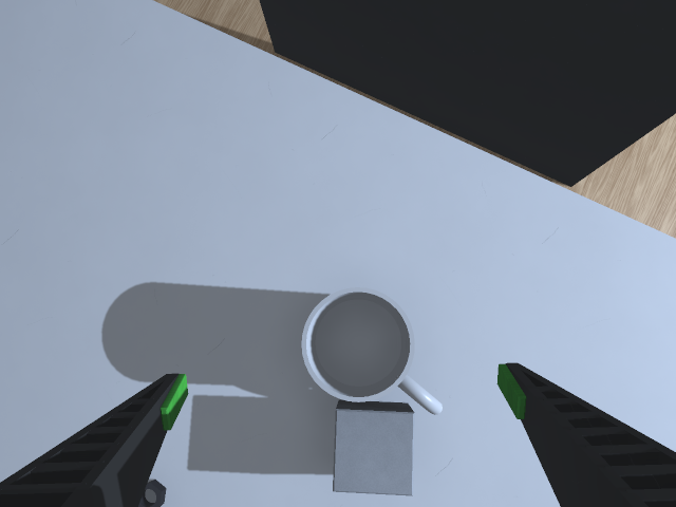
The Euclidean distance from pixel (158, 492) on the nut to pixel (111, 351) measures 0.115 m.
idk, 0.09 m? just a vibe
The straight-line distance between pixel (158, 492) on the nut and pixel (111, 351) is 0.115 m.
